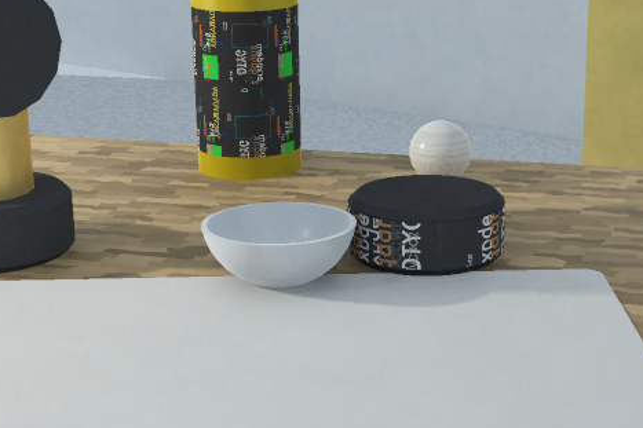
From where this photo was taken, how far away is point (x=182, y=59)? 551.2 cm
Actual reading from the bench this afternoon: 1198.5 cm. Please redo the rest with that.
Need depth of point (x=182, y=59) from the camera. 1198.5 cm
